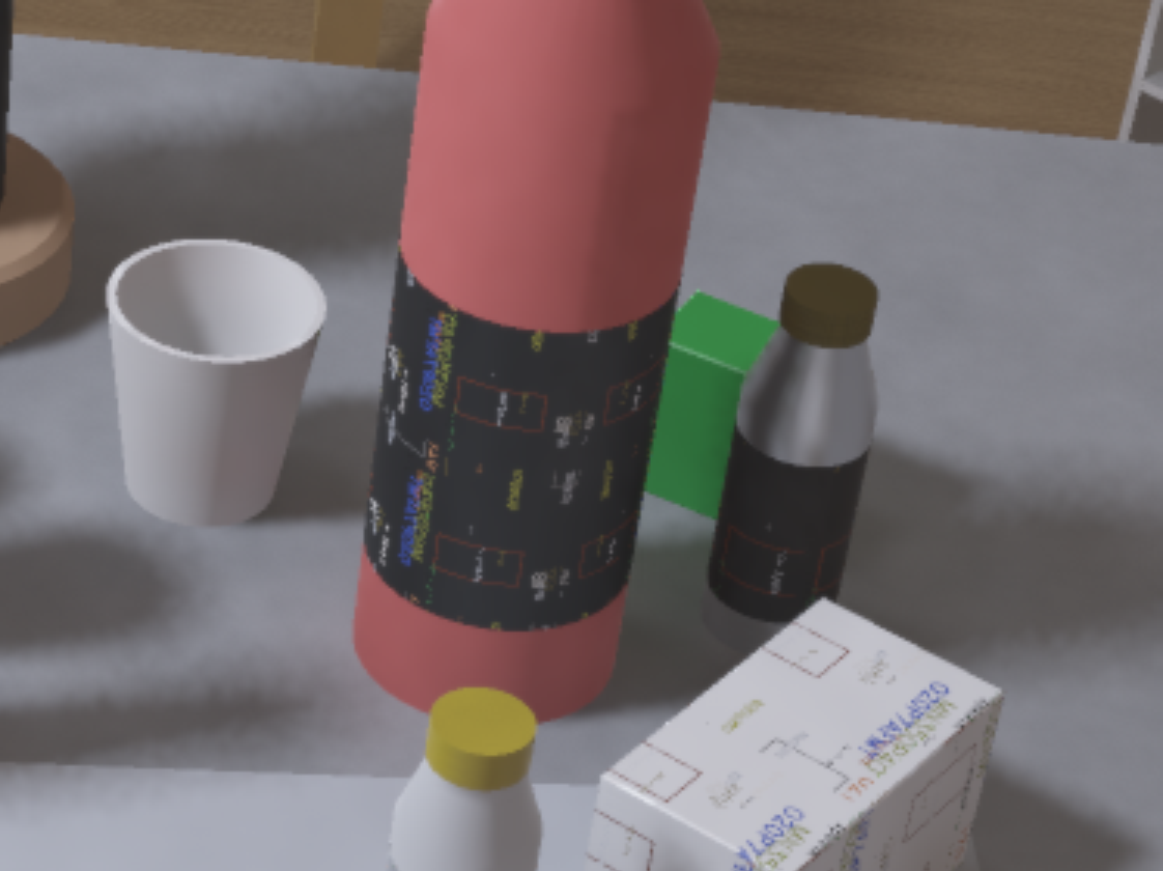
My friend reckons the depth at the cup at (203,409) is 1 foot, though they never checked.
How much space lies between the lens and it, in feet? Roughly 5 feet
